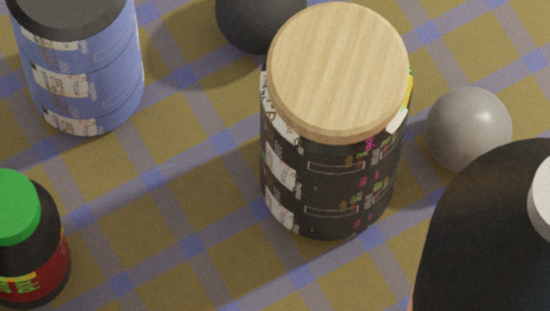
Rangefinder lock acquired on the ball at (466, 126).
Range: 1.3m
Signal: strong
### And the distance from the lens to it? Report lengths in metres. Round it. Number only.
1.3

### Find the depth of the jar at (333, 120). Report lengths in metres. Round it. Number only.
1.15

